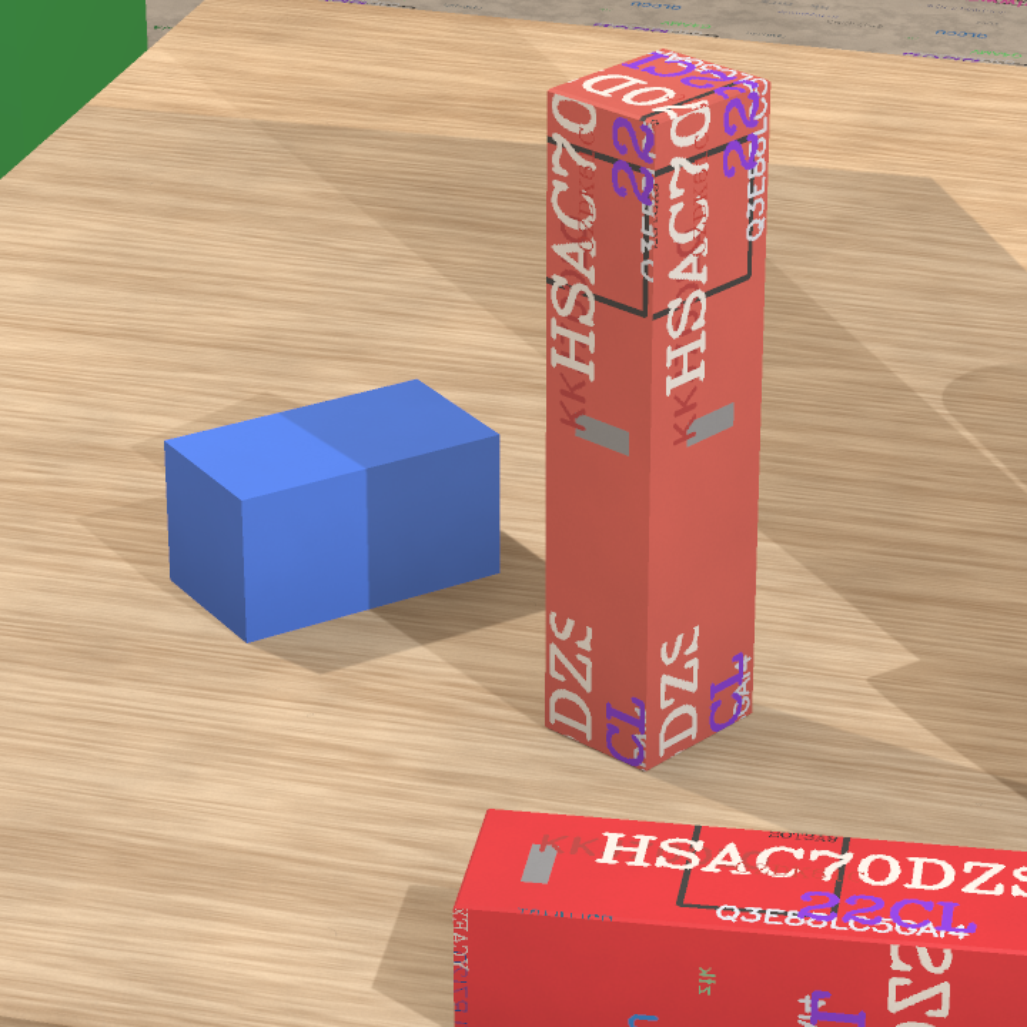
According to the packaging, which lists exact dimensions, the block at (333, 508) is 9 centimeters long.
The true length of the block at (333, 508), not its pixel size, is 9 centimeters.
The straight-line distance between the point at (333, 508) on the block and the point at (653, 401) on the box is 13 centimeters.
